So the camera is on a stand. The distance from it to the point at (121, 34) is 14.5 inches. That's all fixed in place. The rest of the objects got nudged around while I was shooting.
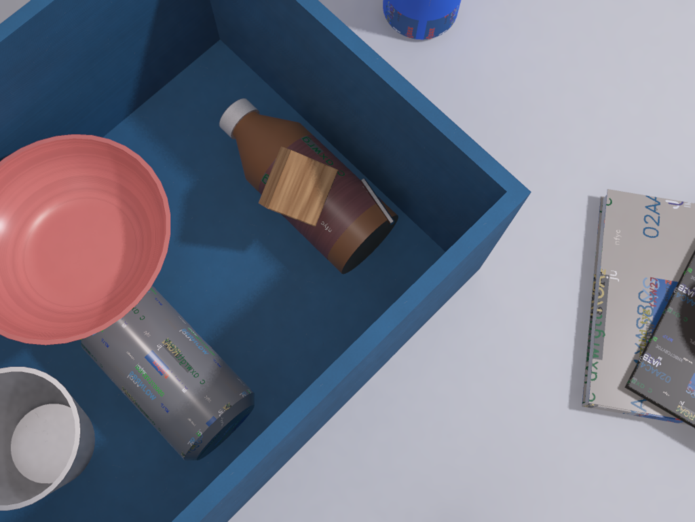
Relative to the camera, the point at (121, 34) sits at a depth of 14.5 inches.
